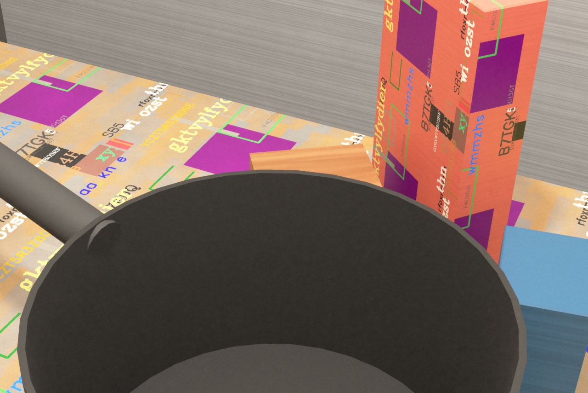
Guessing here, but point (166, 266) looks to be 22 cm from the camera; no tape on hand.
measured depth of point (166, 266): 47 cm
